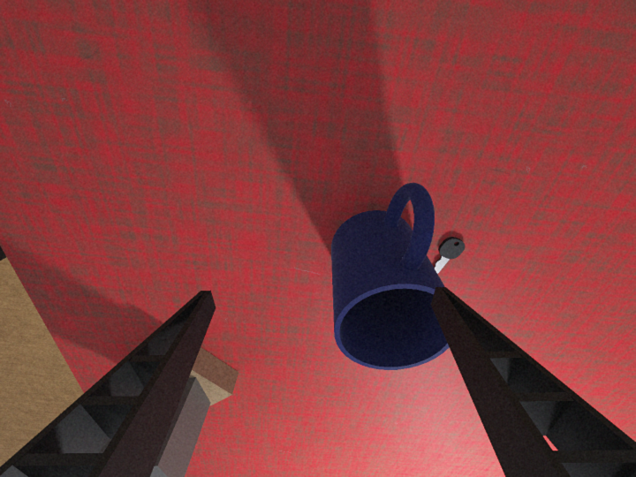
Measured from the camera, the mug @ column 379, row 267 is 5.7 inches away.
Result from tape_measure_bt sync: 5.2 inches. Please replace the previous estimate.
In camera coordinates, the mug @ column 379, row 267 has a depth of 5.2 inches.
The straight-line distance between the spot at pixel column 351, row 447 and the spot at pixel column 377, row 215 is 13.7 inches.
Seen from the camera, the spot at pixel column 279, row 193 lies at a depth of 7.1 inches.
